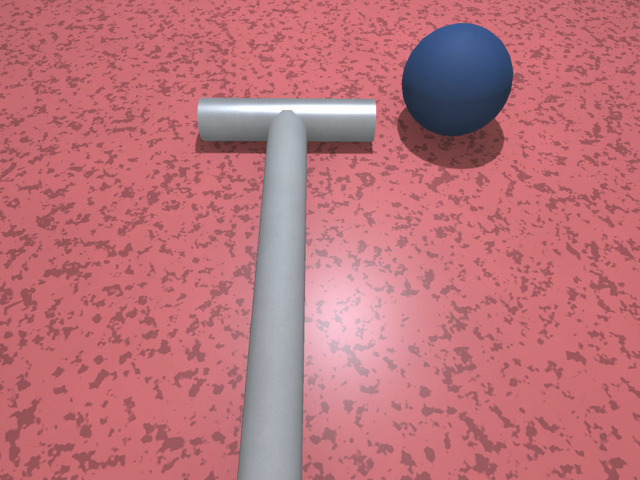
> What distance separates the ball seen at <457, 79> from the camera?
approx. 26 centimetres
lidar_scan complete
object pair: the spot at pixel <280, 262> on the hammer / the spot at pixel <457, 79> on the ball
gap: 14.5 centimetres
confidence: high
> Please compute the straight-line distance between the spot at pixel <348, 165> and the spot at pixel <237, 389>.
approx. 15.3 centimetres
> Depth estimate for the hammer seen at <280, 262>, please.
approx. 22.1 centimetres
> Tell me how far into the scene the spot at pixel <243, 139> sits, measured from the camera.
approx. 29.5 centimetres
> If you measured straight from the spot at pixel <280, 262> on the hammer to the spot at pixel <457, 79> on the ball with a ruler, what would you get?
14.5 centimetres
